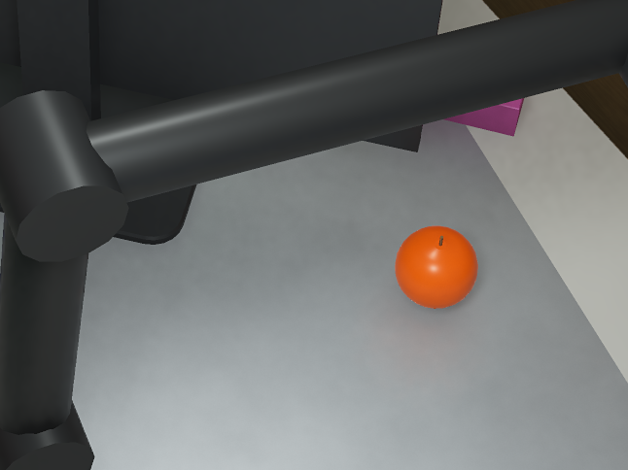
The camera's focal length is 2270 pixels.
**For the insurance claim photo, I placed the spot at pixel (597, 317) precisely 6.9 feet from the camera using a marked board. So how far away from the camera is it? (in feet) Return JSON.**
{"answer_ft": 6.9}

